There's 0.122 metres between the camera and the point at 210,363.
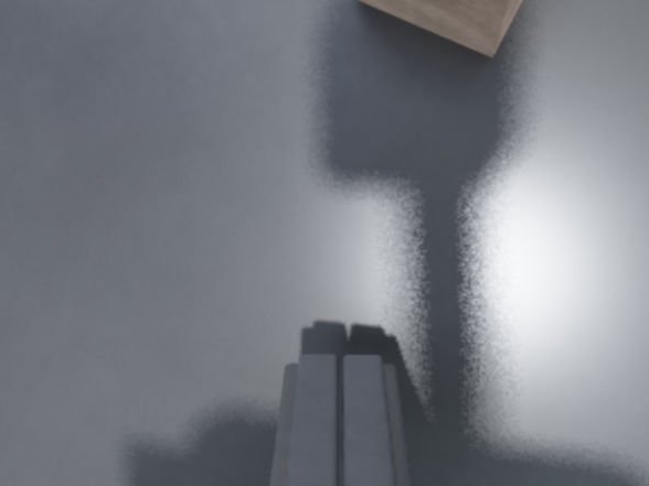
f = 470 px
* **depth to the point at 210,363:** 0.122 metres
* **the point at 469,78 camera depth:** 0.1 metres
